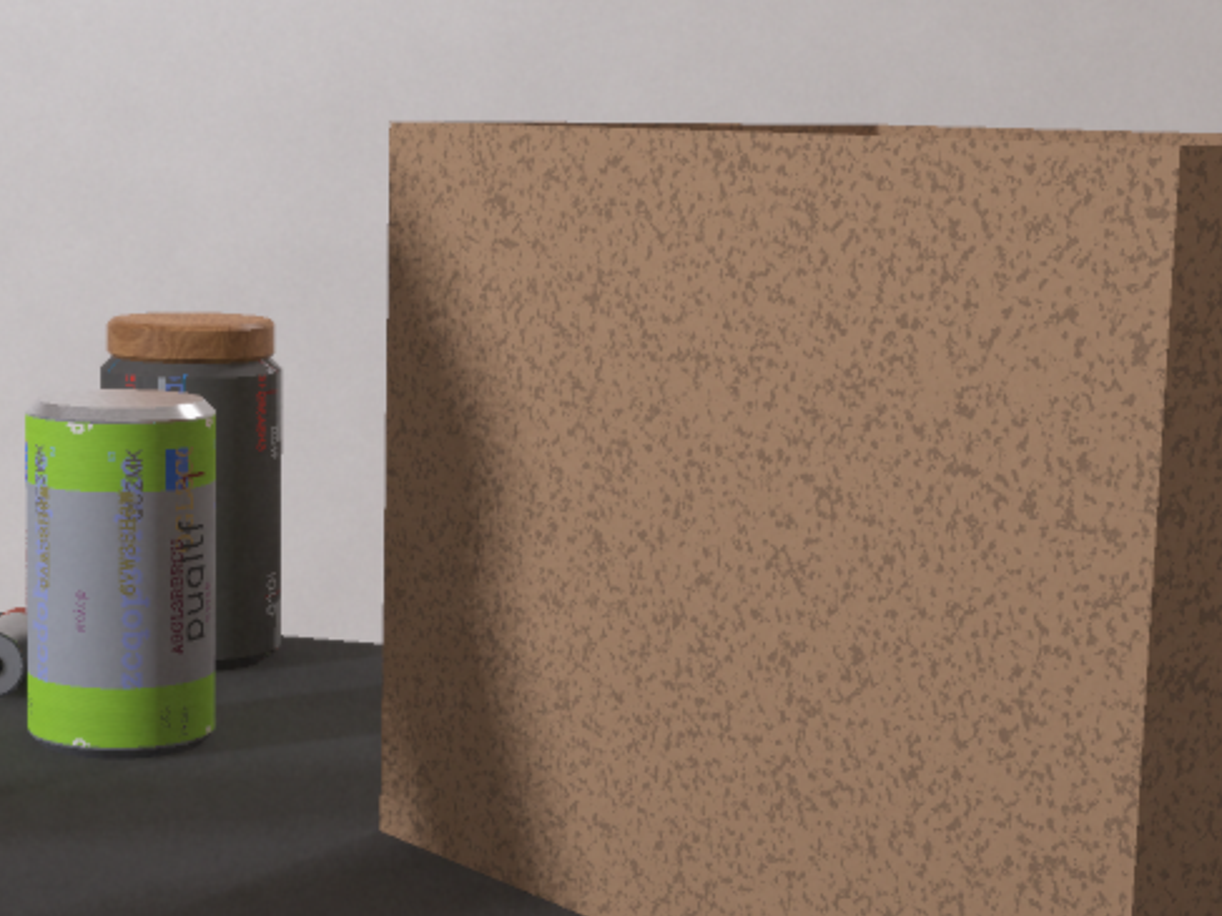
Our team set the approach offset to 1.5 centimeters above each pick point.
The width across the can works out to 6.4 centimeters.
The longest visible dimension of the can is 12.6 centimeters.
